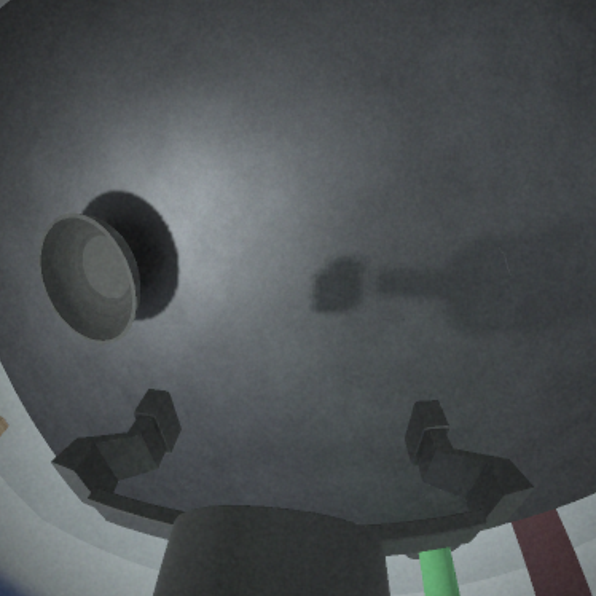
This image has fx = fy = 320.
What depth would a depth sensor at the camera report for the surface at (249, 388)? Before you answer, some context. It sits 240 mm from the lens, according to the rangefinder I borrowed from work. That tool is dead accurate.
240 mm
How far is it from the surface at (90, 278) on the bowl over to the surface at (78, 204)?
~56 mm
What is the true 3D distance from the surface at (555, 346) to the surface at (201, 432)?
~324 mm
